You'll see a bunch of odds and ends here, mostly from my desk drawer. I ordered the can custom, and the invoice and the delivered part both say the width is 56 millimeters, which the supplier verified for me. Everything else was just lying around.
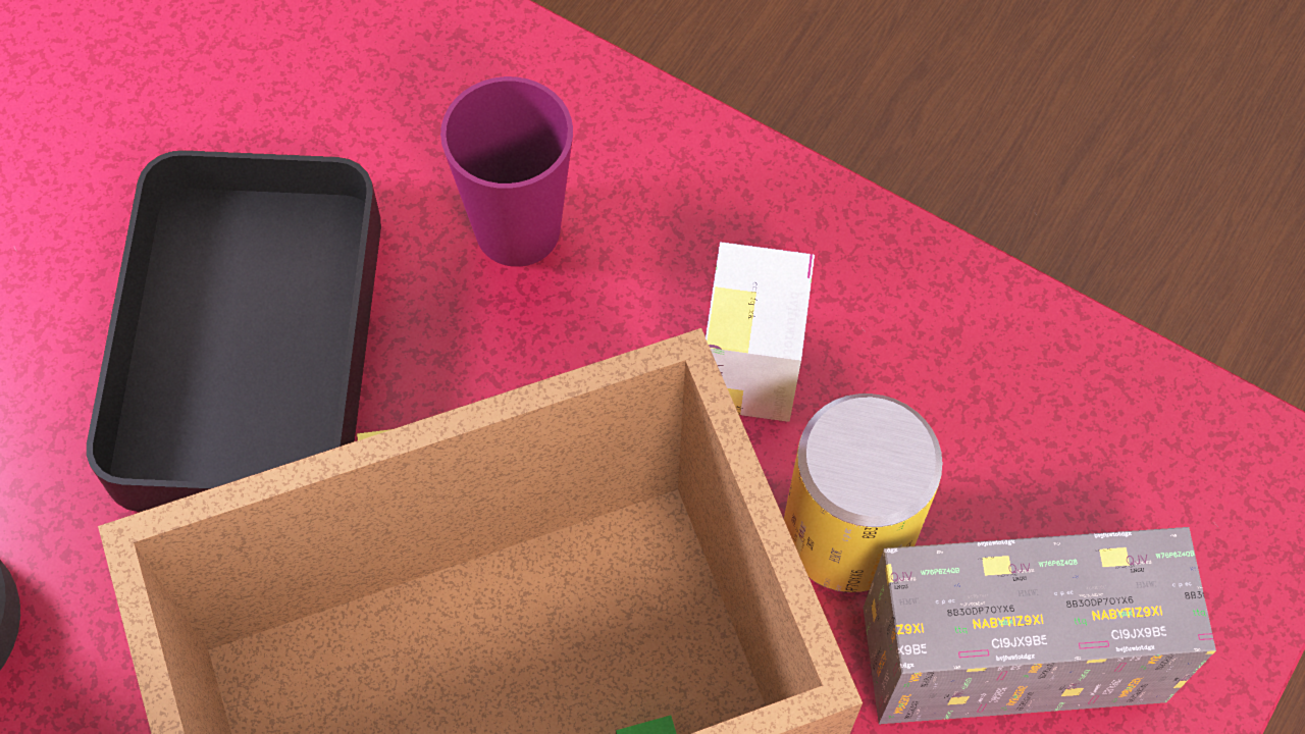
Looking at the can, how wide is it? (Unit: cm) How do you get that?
True size ≈ 5.6 cm (given)
No estimate is needed, so the answer is 5.6 cm.
